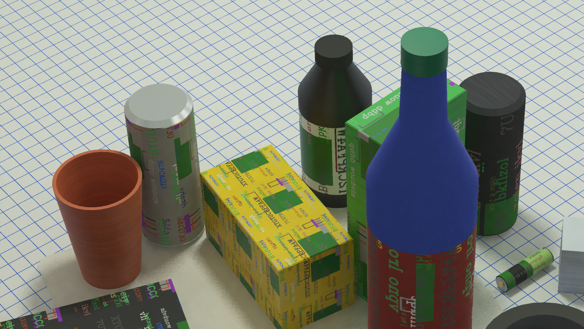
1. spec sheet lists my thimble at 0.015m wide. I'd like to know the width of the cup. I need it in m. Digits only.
0.06
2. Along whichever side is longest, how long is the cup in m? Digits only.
0.11
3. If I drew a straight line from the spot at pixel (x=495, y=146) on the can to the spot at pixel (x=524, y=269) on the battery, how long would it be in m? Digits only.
0.1
